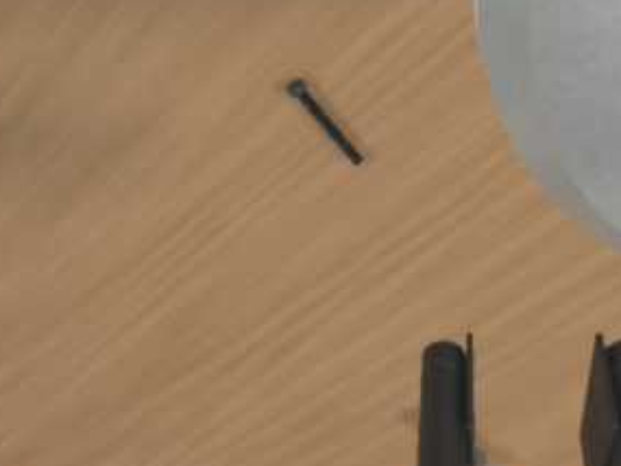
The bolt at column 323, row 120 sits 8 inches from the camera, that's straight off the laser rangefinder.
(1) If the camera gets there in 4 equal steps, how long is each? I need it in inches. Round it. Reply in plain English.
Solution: That comes to 2 inches.
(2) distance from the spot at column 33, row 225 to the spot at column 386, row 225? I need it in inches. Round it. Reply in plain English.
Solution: Going straight from the spot at column 33, row 225 to the spot at column 386, row 225 covers 4 inches.
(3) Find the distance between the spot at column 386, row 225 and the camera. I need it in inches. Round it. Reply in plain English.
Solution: The z-distance from the camera to the spot at column 386, row 225 is 9 inches.
